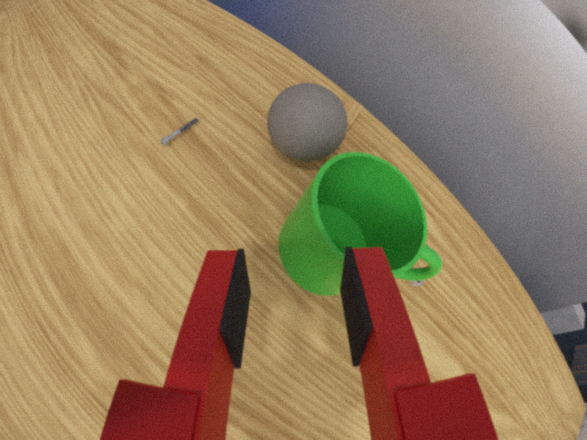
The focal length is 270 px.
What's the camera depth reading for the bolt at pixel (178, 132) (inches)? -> 8.2
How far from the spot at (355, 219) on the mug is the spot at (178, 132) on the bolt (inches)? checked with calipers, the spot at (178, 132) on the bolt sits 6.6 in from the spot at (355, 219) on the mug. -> 6.6
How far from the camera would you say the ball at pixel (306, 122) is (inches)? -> 7.3
